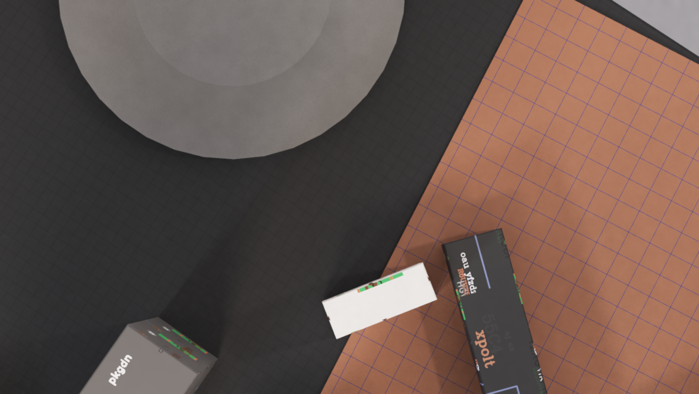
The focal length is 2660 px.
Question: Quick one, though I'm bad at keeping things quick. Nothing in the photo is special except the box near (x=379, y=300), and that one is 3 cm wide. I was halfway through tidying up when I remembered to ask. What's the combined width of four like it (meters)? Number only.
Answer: 0.12

